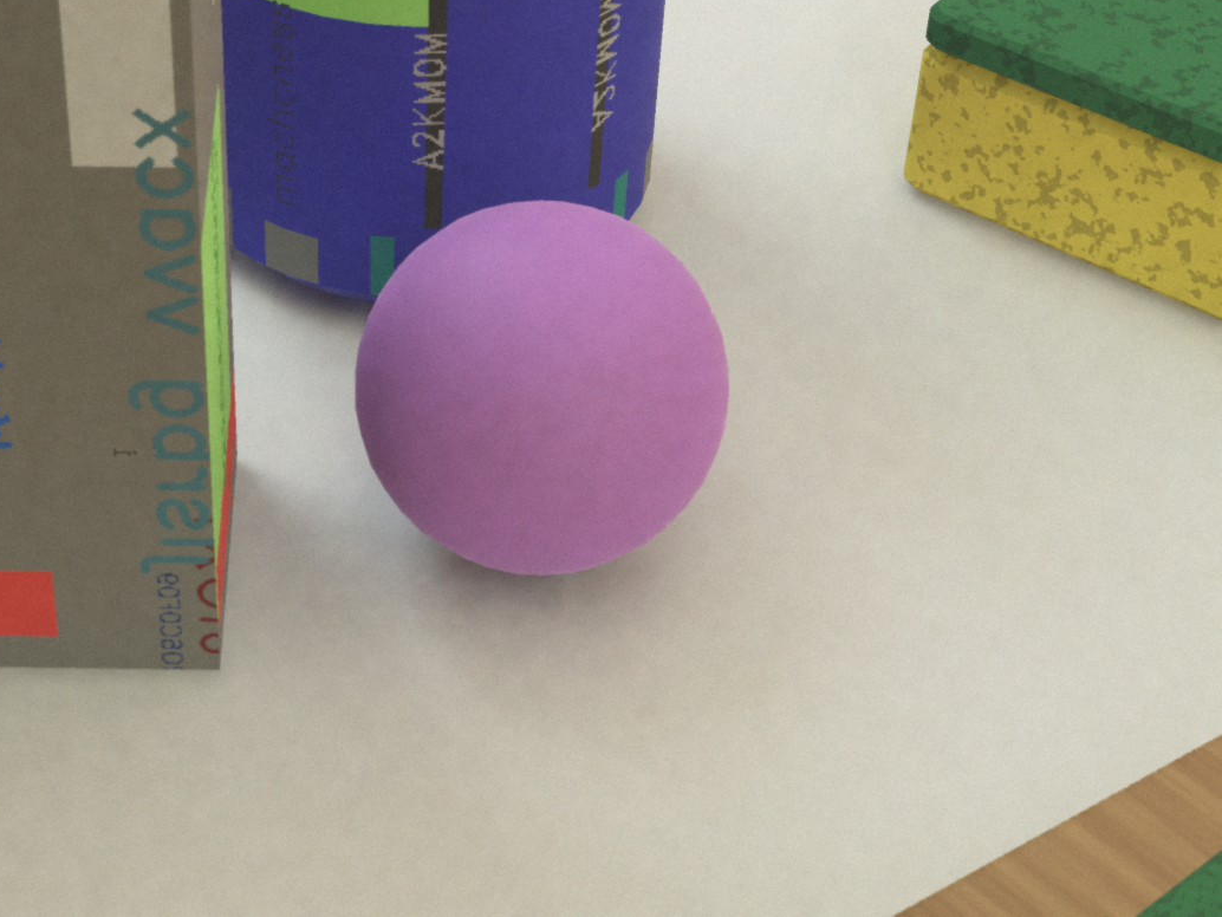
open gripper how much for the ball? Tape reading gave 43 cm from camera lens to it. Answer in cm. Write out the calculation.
Depth = 43.0 cm (as stated)
Opposite edges: (355, 388), (728, 388)
Size in pixels = 728 - 355 = 373 px
Focal length: about 2730 px
Real size = depth * size in pixels / focal length = 43.0 * 373 / 2730 = 5.9 cm
